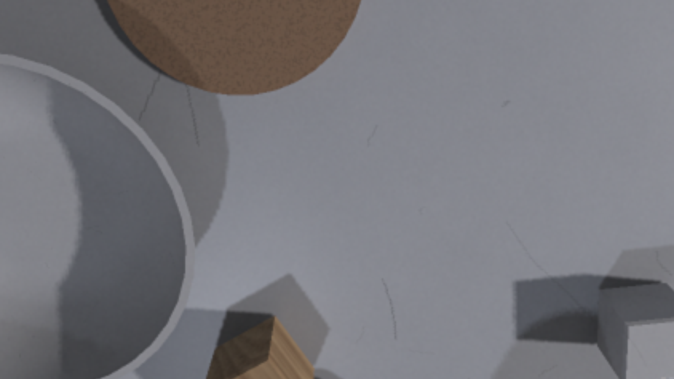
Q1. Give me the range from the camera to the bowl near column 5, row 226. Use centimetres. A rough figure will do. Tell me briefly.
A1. 24 centimeters or so.

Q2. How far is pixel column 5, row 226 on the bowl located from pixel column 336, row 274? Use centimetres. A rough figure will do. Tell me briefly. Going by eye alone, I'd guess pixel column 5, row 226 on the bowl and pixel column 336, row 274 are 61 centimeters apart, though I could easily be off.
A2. Approximately 12 centimeters.

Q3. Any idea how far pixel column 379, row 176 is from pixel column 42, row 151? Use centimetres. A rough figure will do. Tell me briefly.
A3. About 12 centimeters apart.

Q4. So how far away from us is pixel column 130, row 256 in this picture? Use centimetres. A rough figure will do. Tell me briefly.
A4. Approximately 25 centimeters.

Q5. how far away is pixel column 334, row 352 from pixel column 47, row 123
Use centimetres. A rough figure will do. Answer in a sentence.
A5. It comes to 14 centimeters.

